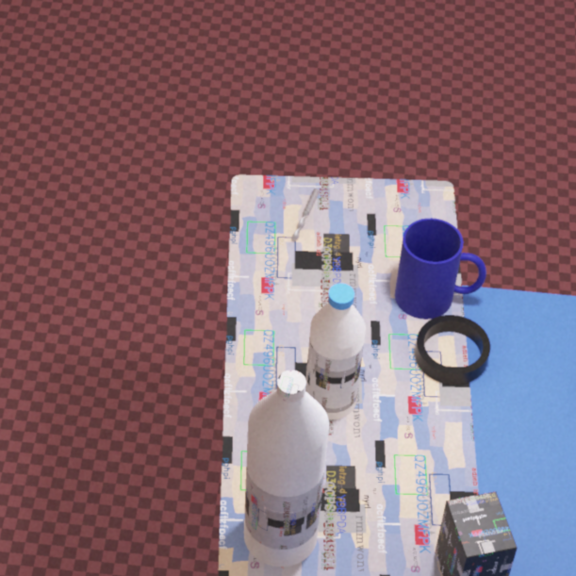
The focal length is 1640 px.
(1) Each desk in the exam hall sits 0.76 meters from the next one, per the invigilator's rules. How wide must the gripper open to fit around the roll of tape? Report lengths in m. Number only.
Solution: 0.1
